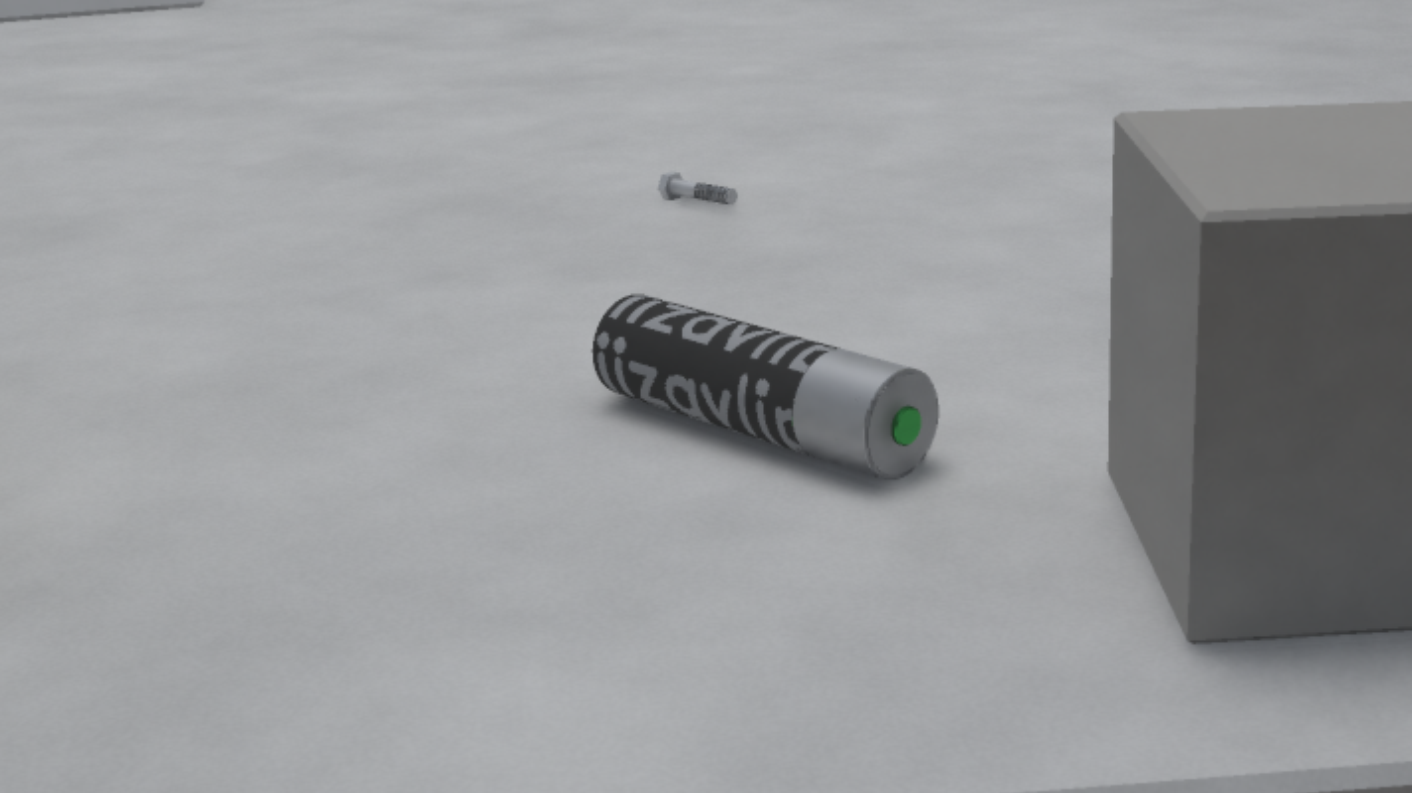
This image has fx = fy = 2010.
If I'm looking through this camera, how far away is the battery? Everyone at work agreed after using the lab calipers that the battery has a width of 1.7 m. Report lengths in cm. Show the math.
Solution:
1.7 m can't be right, so I'll go by the picture.
True span ≈ 1.7 cm
Edges: (749, 434), (780, 334)
Span in the image = √((780 - 749)² + (434 - 334)²) = 105 px
Distance = focal length · true span / span in the image = 2010 · 1.7 / 105 = 32.5 cm
